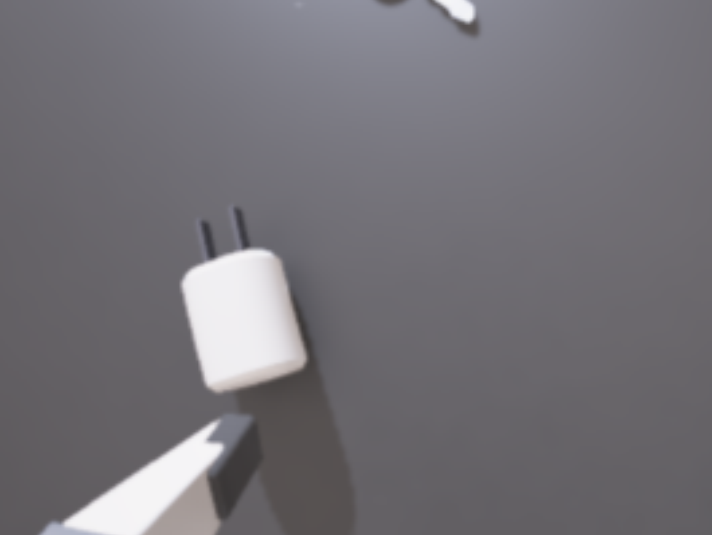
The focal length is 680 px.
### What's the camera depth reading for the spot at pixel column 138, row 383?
Around 24 cm

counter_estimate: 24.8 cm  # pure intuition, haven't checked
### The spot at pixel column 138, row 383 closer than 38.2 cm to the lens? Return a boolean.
True

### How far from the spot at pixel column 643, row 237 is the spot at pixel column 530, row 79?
Around 6.2 cm

